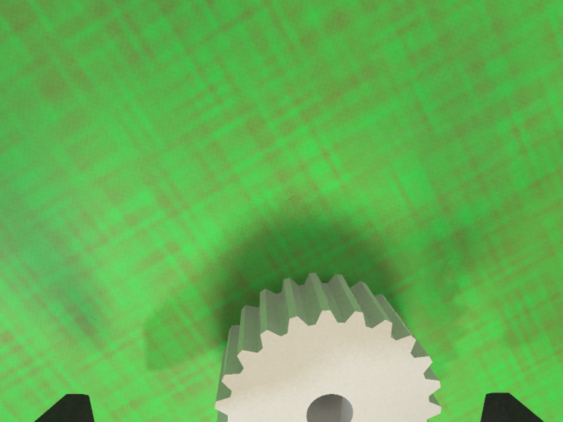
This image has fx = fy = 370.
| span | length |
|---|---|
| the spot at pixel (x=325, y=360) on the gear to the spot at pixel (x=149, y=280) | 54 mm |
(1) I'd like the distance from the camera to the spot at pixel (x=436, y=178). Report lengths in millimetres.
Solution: 105 mm
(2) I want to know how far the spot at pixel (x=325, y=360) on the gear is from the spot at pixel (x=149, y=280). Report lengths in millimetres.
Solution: 54 mm
